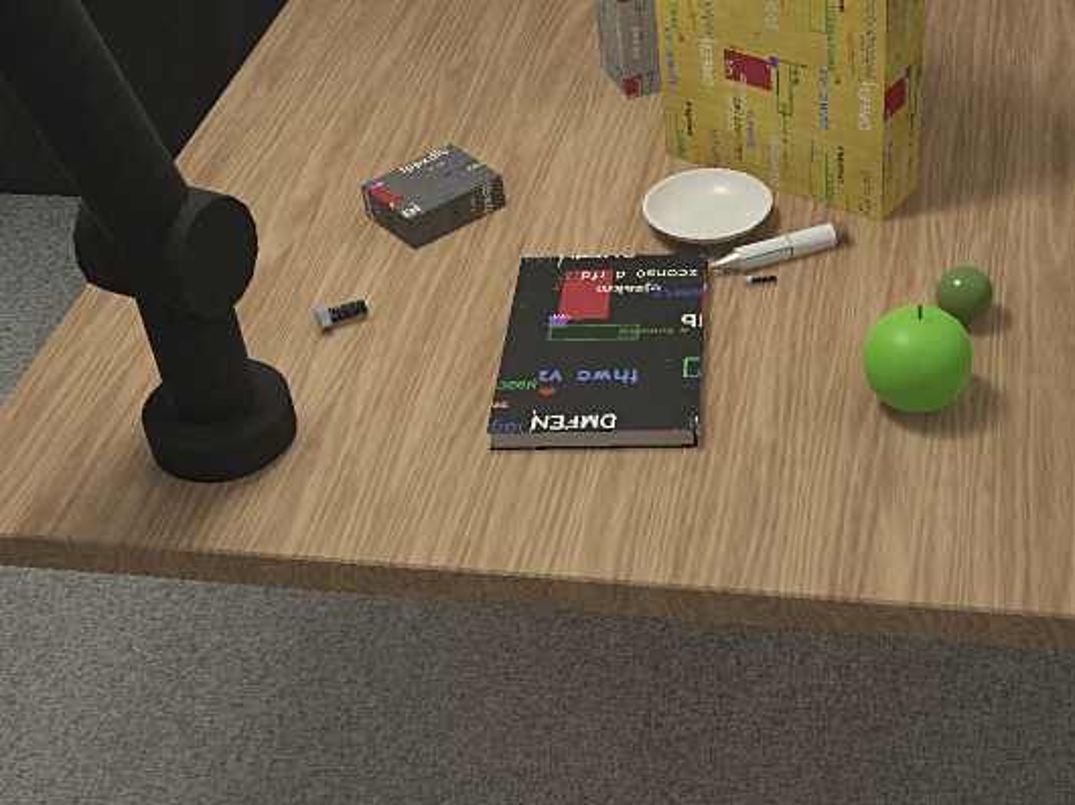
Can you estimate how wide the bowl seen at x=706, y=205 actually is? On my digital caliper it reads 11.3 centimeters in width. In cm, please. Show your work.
True span ≈ 11.3 cm (as stated)
Answer: 11.3 cm
